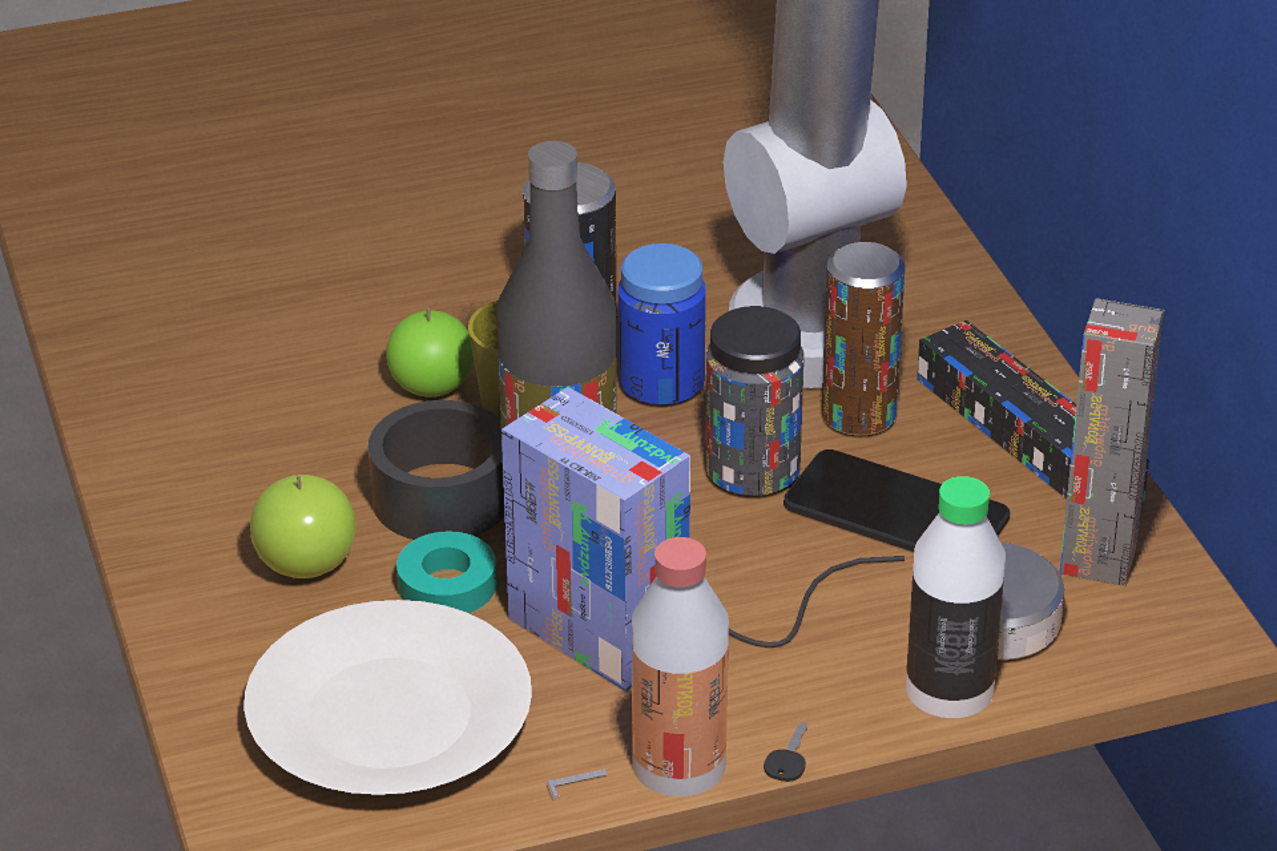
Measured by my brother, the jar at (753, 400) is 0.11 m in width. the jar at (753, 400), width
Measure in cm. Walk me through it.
Physical span ≈ 11.0 cm, as given
So the width is 11.0 cm.
